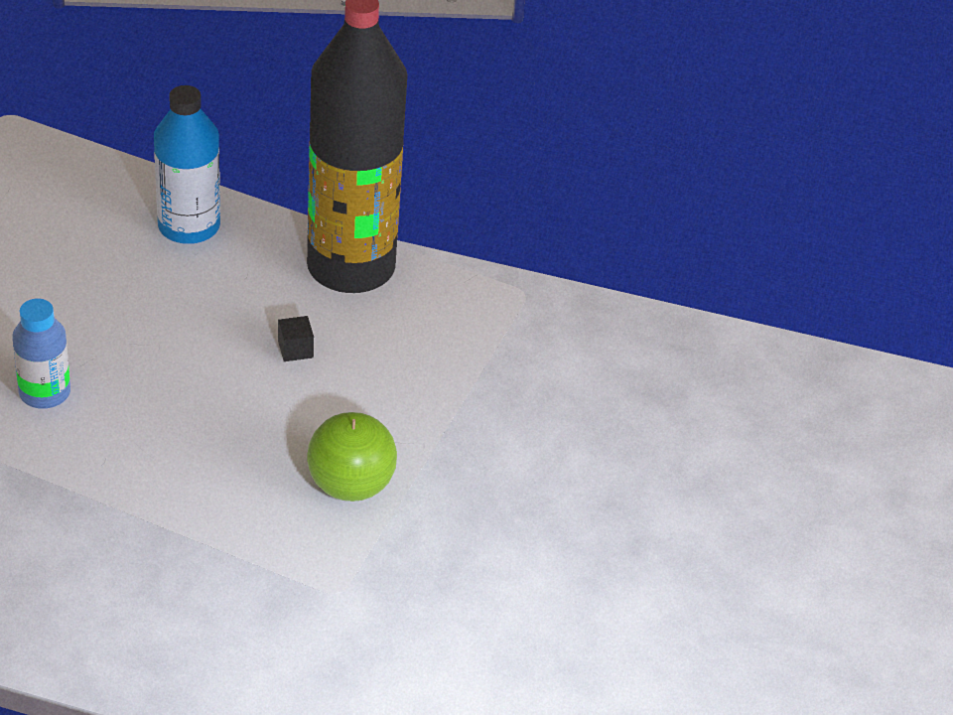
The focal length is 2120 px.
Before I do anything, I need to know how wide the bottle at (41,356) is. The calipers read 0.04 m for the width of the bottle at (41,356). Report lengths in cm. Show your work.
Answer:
Actual span = 4.0 cm (from the question)
Answer: 4.0 cm
